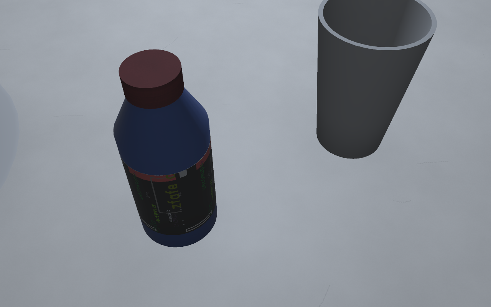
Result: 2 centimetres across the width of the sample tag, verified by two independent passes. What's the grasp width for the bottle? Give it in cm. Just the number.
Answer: 4.9
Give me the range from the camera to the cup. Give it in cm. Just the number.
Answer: 27.4
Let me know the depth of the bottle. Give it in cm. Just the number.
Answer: 23
